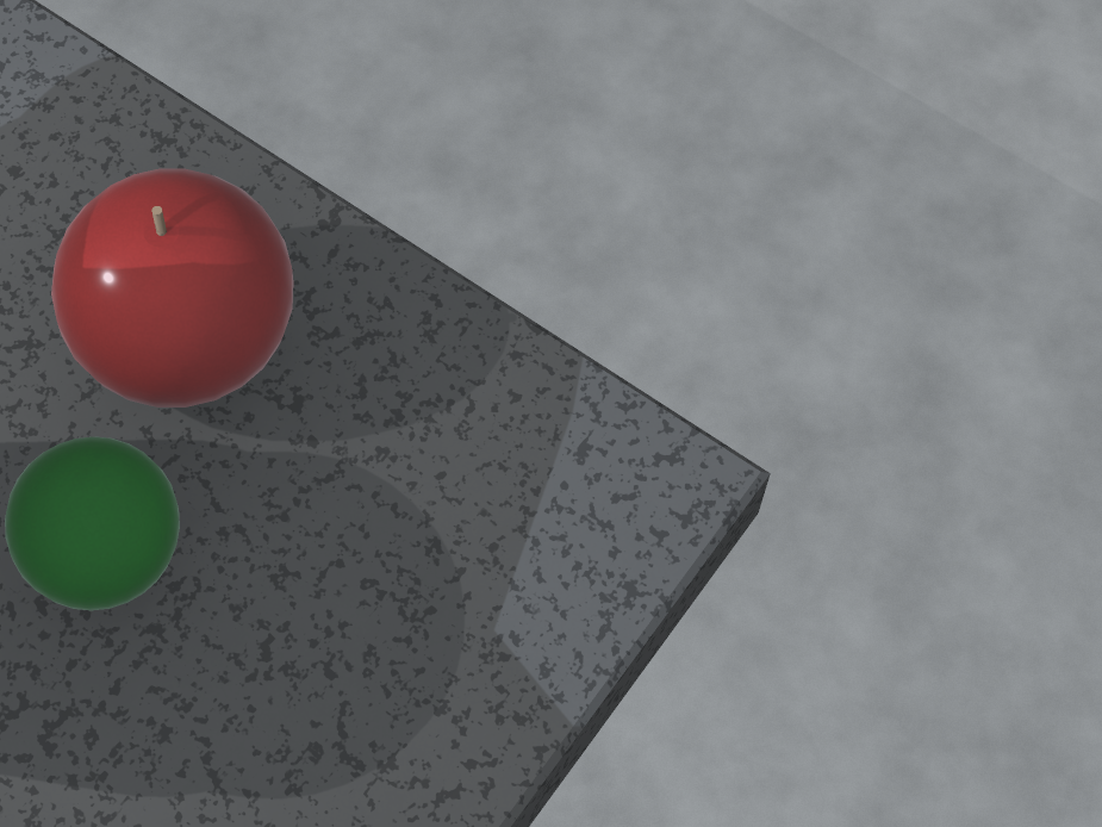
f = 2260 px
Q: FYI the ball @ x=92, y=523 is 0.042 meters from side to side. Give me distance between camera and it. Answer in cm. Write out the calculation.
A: Physical size ~ 4.2 cm, as given
Endpoints: (30, 584), (153, 461)
Apparent size = sqrt((153 - 30)**2 + (584 - 461)**2) = 174 px
Depth = focal length * physical size / apparent size = 2260 * 4.2 / 174 = 54.6 cm
